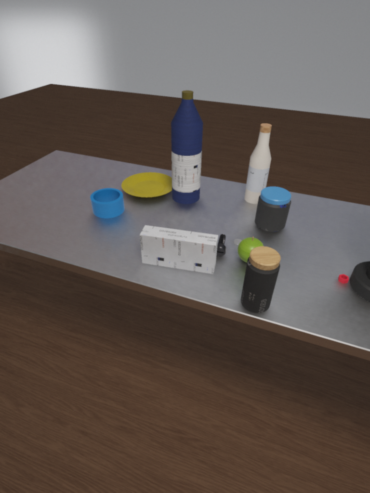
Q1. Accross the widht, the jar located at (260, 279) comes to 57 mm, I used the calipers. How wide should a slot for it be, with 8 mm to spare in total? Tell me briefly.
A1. That comes to 65 mm.

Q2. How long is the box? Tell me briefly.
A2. Along its longest axis, the box measures 171 mm.

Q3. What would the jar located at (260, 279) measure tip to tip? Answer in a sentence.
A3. The true length of the jar located at (260, 279), not its pixel size, is 137 mm.

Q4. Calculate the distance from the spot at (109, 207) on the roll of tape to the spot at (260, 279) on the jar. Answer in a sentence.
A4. Taking depth into account, the spot at (109, 207) on the roll of tape and the spot at (260, 279) on the jar are 497 mm apart.

